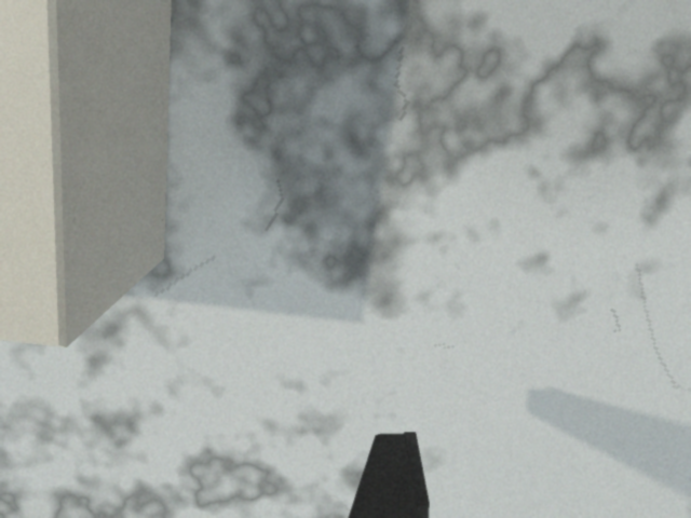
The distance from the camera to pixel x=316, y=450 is 6 in.
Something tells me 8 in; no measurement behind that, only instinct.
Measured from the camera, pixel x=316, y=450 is 6 in away.
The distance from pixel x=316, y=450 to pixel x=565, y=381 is 3 in.
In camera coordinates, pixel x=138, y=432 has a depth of 6 in.
